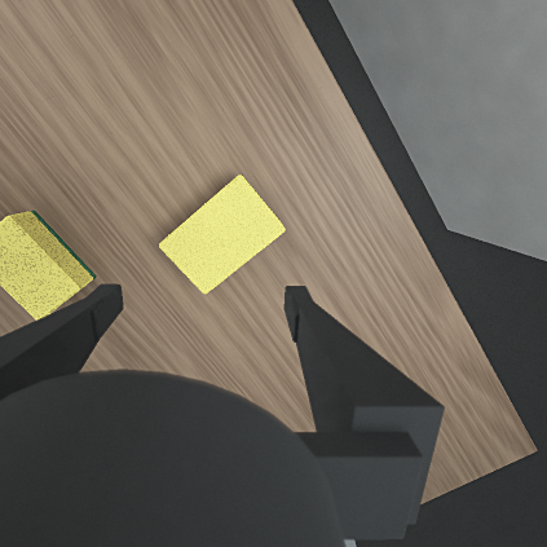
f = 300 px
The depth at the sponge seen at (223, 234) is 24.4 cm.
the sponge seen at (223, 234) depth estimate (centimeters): 24.4
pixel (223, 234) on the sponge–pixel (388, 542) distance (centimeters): 158.8
